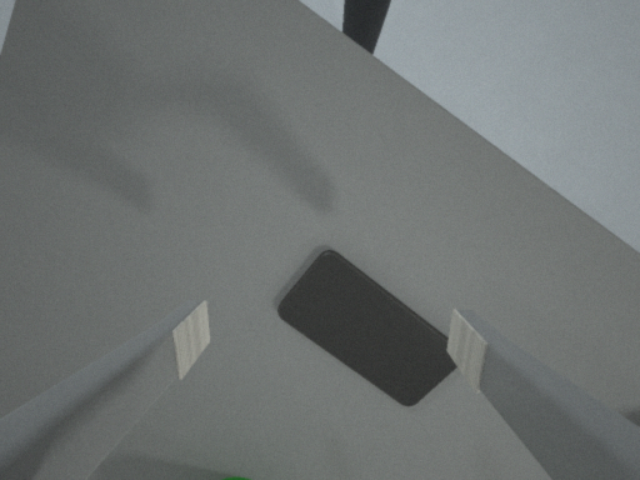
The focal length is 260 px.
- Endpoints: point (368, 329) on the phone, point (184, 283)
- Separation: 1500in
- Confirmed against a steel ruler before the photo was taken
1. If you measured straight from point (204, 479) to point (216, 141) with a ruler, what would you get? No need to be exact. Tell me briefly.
About 13in.
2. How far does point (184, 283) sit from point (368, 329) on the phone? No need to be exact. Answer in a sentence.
Roughly 6in. The 1500in figure must have the wrong number or unit.
